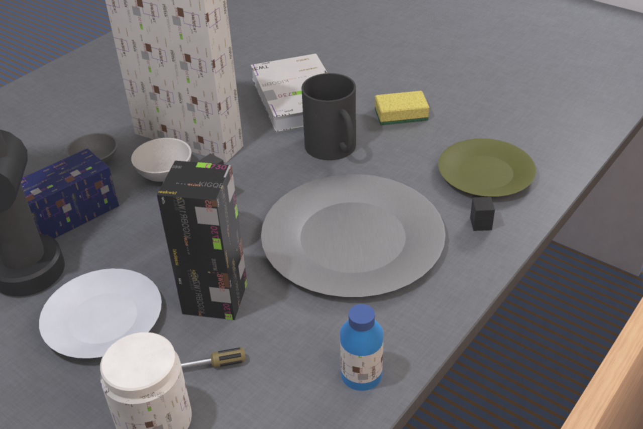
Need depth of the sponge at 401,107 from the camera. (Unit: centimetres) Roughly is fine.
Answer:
136 cm from the camera.
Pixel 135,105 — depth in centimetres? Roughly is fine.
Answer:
The depth is 133 cm.
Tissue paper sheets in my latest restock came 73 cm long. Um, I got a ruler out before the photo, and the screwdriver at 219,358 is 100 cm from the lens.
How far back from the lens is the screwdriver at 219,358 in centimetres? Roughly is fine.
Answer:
That's 100 cm.
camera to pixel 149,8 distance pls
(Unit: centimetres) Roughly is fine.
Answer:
The camera is 122 cm from pixel 149,8.
